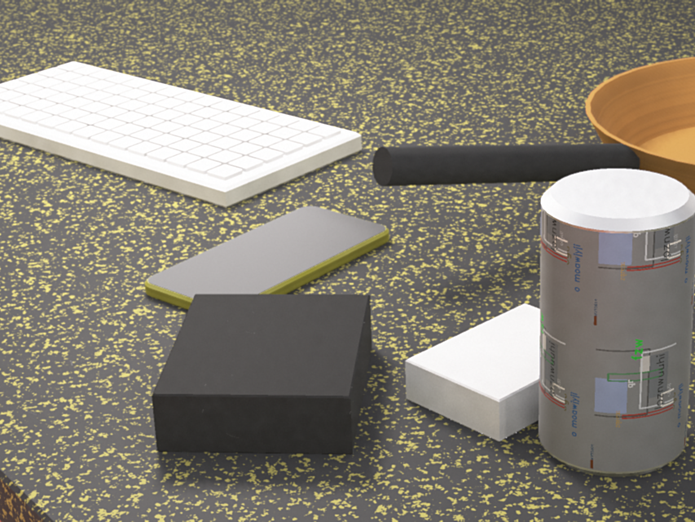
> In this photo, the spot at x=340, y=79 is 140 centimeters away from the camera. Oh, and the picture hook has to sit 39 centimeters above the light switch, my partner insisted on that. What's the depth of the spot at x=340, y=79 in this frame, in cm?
140 centimeters.
